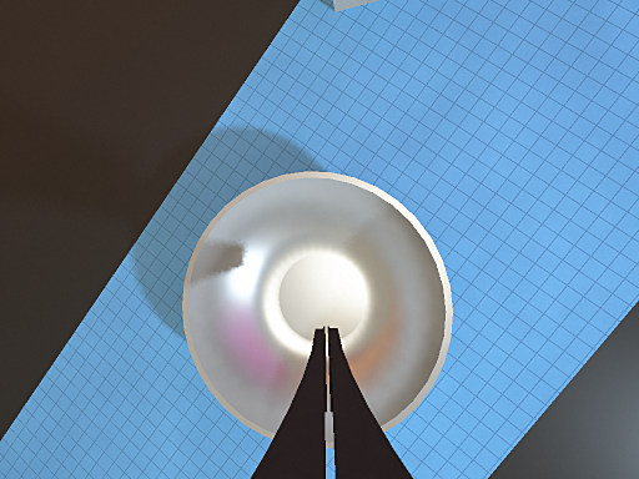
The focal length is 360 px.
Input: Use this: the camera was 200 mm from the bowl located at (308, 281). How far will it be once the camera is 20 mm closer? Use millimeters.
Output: 180 mm
